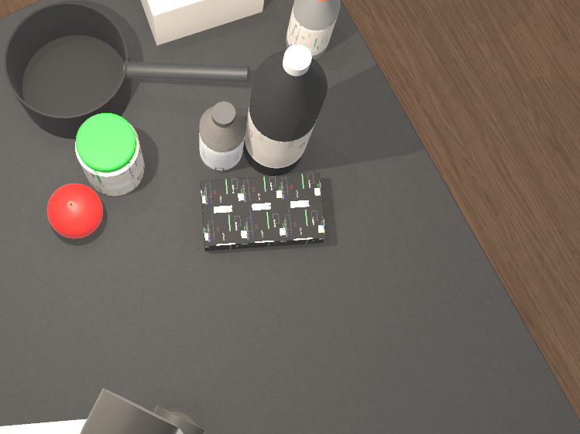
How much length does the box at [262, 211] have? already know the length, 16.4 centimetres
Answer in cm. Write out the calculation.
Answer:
Actual size = 16.4 cm (your figure)
No estimate is needed, so the answer is 16.4 cm.
